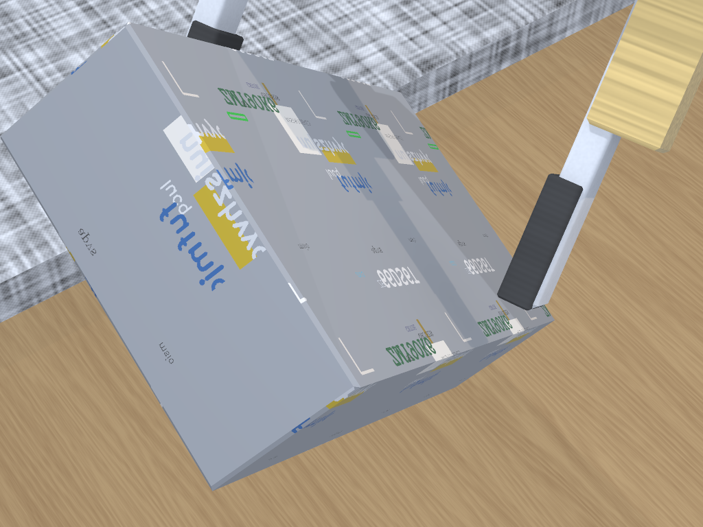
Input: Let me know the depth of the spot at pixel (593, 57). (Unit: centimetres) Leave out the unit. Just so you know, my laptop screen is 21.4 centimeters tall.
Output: 160.8
